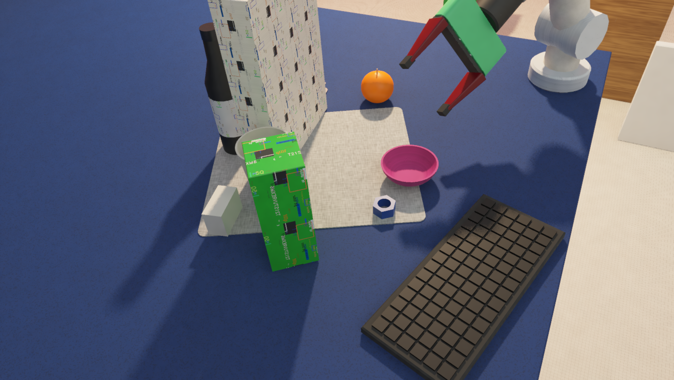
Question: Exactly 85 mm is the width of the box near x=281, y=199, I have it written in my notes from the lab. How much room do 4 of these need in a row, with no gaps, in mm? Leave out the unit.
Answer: 340

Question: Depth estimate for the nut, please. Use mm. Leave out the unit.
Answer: 960

